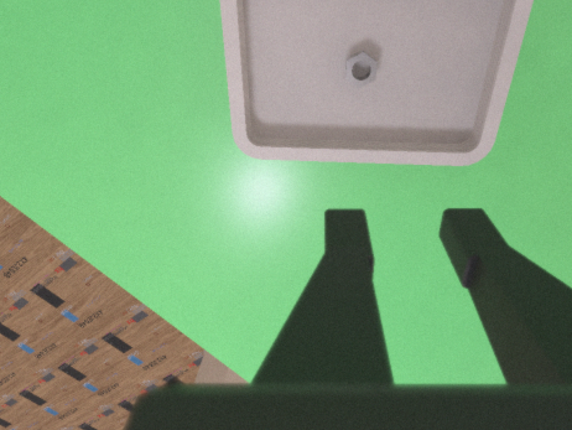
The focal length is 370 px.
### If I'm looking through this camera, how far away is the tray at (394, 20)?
18.7 cm

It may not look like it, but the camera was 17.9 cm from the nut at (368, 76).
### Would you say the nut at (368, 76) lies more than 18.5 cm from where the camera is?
no

